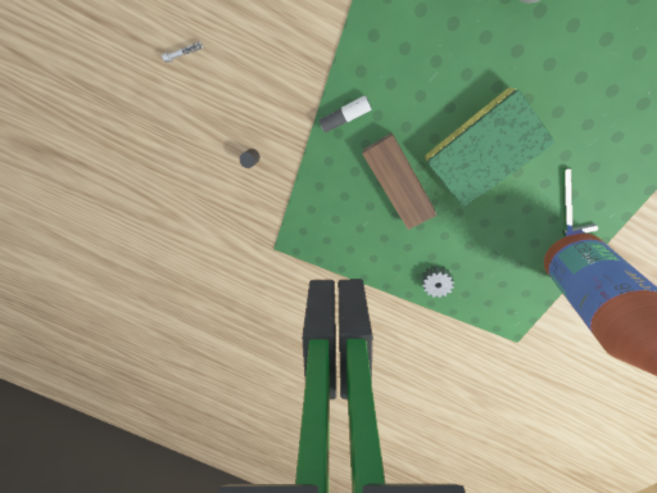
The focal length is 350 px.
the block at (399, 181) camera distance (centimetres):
34.9
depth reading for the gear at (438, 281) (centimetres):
40
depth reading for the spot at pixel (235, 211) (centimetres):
41.7
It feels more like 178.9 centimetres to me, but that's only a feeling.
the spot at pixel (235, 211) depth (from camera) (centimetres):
41.7
